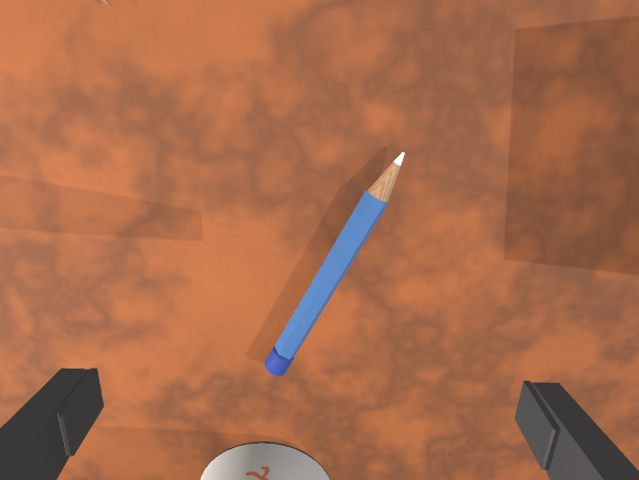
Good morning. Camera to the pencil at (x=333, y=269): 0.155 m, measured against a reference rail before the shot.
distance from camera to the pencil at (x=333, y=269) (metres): 0.155
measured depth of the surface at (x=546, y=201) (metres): 0.154
